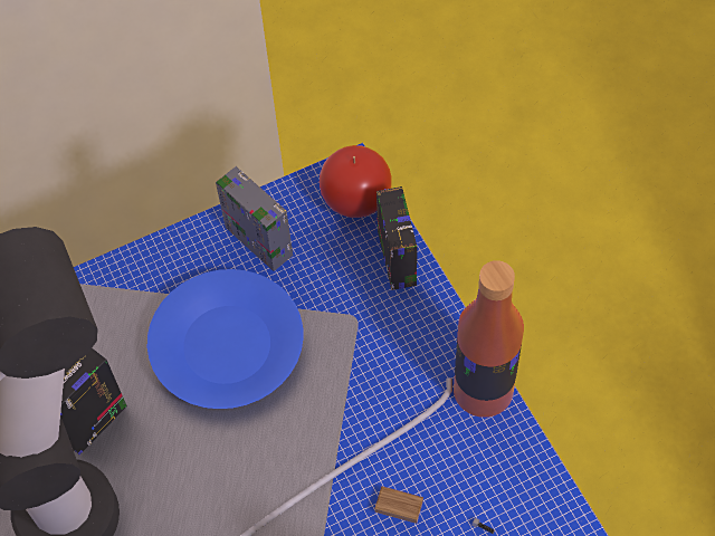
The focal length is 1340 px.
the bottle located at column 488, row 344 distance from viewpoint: 47.3 in
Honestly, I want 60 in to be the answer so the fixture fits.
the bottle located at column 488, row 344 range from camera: 47.3 in
